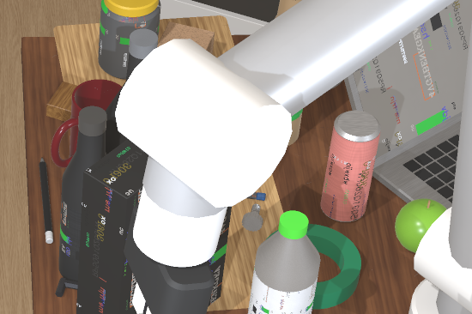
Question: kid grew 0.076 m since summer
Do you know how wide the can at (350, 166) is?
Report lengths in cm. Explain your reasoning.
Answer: Depth ~ 230.3 cm
Edges: (328, 162), (373, 170)
Size in pixels = sqrt((373 - 328)**2 + (170 - 162)**2) = 46 px
Focal length ~ 2010 px
True size = depth * size in pixels / focal length = 230.3 * 46 / 2010 = 5.3 cm
